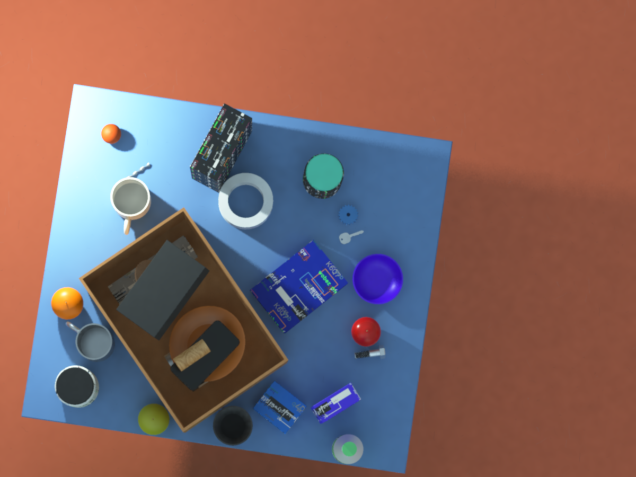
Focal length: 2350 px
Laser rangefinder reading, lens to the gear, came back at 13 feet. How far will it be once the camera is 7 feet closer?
6 feet
